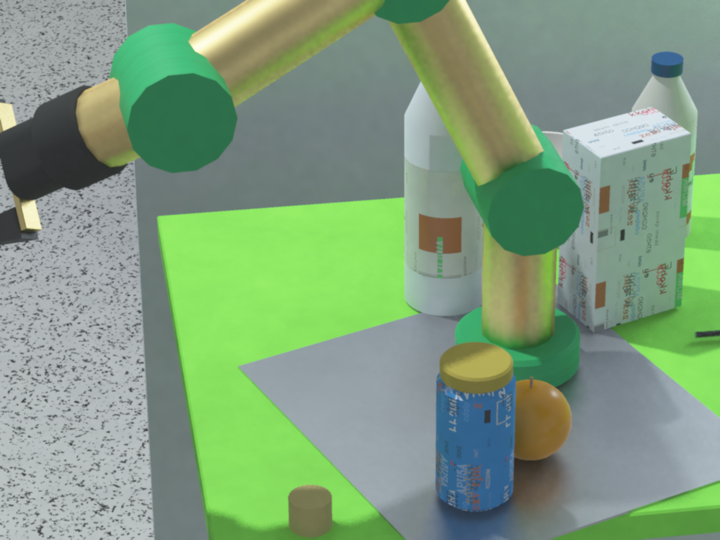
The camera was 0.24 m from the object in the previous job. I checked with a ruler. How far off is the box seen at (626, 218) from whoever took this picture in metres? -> 2.48 m
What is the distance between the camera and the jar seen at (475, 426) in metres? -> 2.24 m
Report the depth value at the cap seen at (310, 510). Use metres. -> 2.25 m
